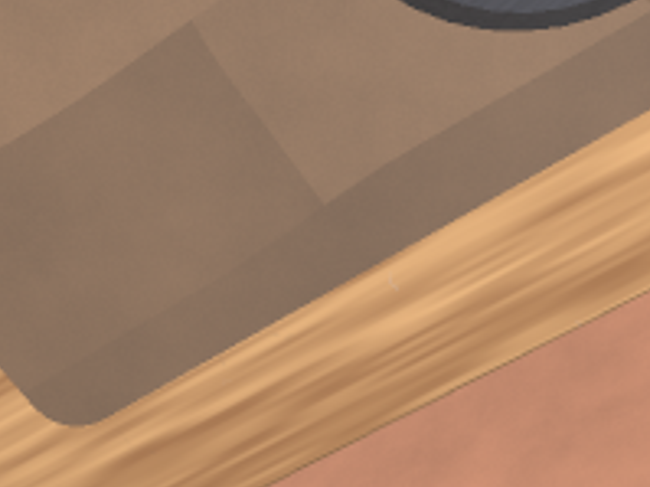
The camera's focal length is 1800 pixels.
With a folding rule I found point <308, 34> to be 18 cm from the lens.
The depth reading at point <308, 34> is 18 cm.
